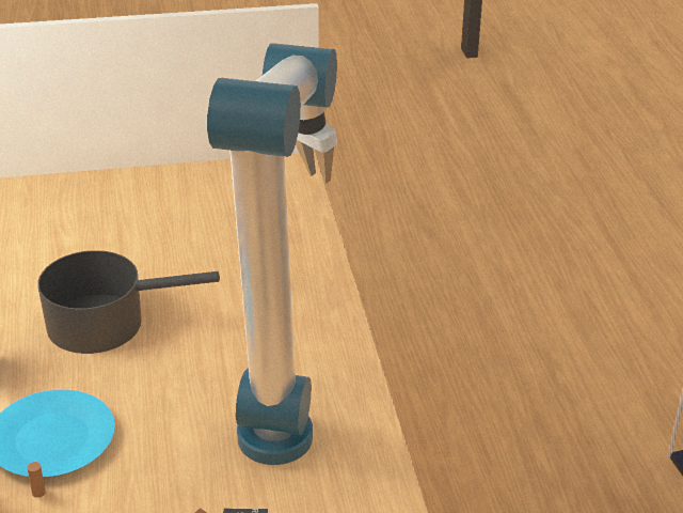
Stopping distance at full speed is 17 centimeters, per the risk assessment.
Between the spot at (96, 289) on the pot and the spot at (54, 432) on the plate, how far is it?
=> Estimated: 42 centimeters.
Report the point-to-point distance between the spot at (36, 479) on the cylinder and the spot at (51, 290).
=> I'd say 53 centimeters.
